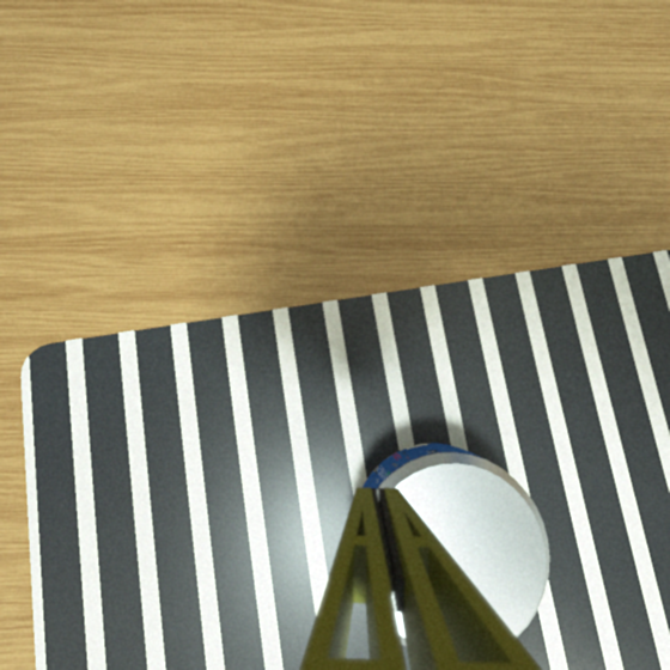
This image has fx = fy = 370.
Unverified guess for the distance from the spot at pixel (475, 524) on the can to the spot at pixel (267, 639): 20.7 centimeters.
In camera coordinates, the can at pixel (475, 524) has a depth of 15.9 centimeters.
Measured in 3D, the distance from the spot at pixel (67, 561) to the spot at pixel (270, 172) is 23.1 centimeters.
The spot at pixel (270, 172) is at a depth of 21.5 centimeters.
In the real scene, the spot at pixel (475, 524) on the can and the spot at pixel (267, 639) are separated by 11.9 centimeters, point to point.
